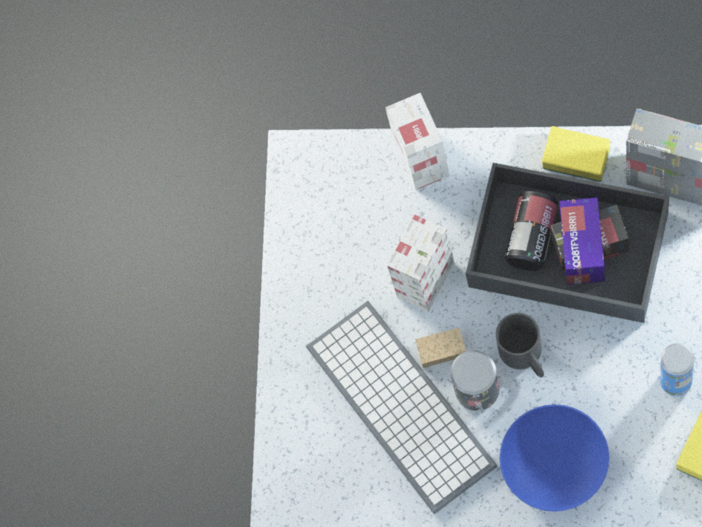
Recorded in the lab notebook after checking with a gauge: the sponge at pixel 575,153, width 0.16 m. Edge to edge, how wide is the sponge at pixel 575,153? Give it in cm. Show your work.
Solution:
Physical size = 16.0 cm, as given
So the width is 16.0 cm.
